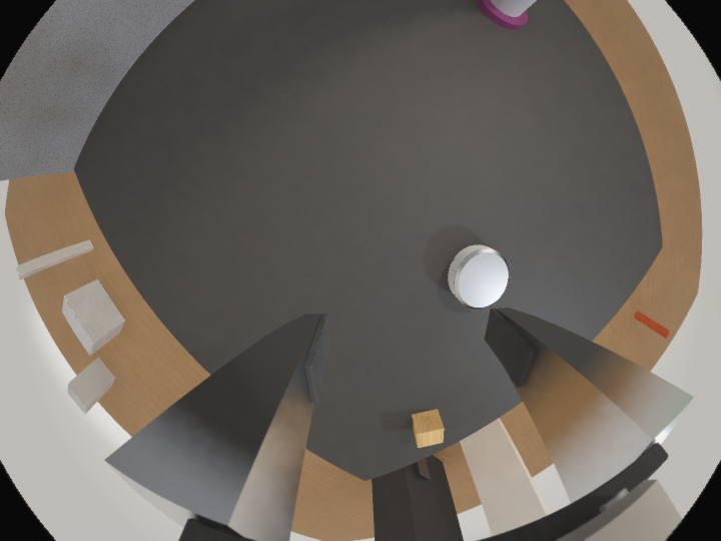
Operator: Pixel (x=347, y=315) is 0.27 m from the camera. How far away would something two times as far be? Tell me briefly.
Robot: That would be 0.54 m.
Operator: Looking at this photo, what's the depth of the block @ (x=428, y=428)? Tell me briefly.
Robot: It's 0.289 m away.
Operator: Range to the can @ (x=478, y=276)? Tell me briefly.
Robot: Depth: 0.231 m.
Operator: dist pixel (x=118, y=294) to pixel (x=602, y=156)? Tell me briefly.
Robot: I get 2.001 m.
